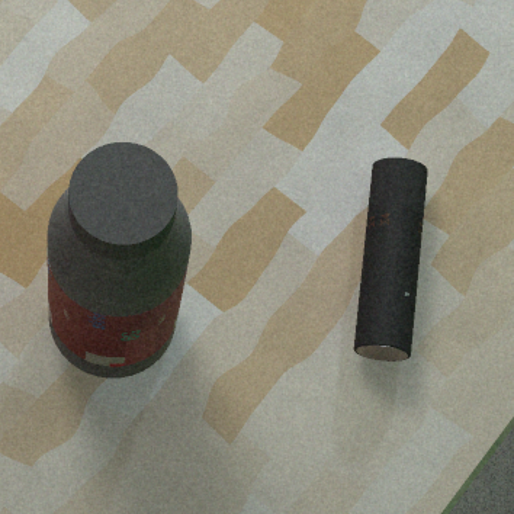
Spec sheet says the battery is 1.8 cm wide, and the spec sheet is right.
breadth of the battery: 1.8 cm.
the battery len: 6.8 cm.
